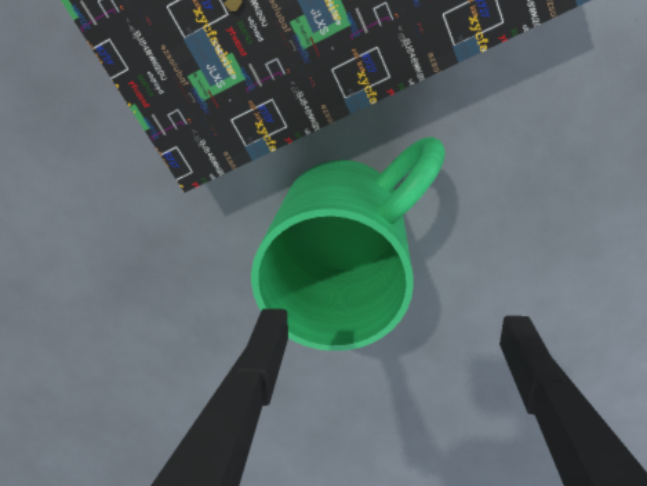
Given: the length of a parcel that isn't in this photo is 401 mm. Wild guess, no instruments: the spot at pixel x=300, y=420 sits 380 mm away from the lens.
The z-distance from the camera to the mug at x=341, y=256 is 267 mm.
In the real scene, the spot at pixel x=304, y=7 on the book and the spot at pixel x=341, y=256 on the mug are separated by 132 mm, point to point.
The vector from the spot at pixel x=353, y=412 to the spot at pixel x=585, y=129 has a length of 231 mm.
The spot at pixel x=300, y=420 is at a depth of 329 mm.
